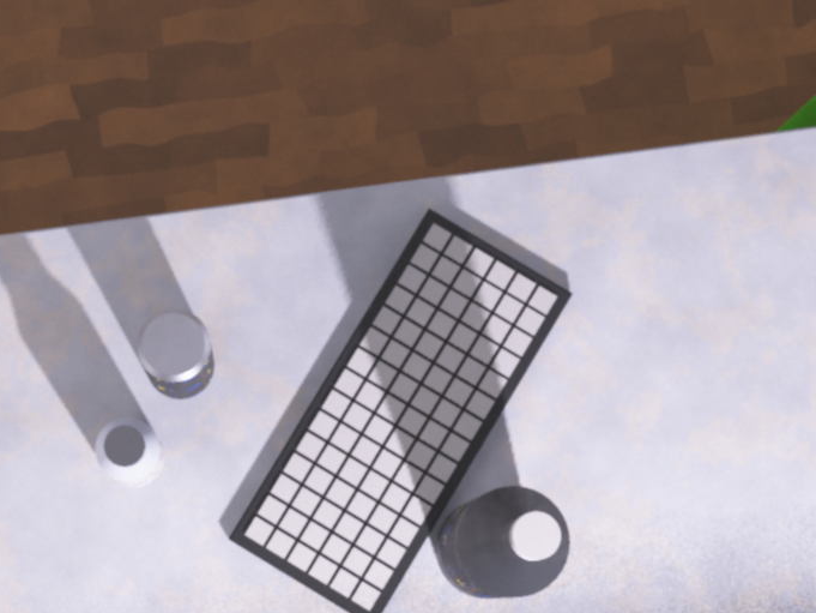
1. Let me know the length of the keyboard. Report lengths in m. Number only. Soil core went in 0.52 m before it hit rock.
0.3
